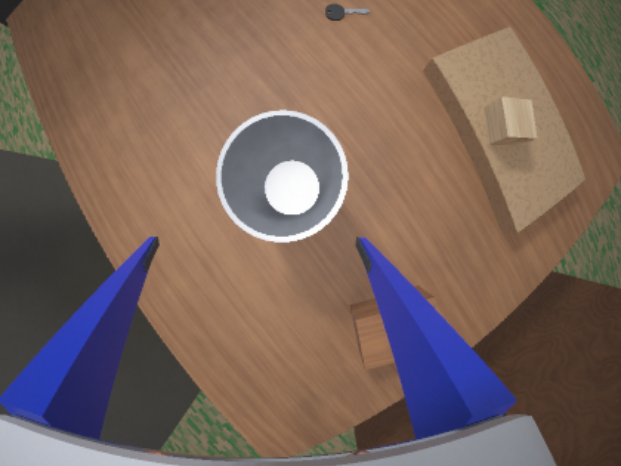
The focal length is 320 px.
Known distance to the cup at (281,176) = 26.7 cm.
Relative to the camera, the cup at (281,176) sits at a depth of 26.7 cm.
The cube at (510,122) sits 20.7 cm from the camera.
